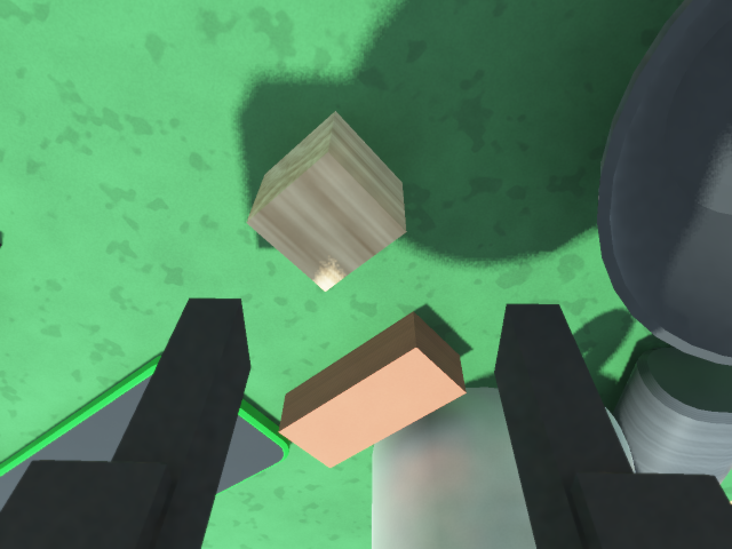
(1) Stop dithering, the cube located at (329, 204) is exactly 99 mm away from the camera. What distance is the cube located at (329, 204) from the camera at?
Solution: 99 mm
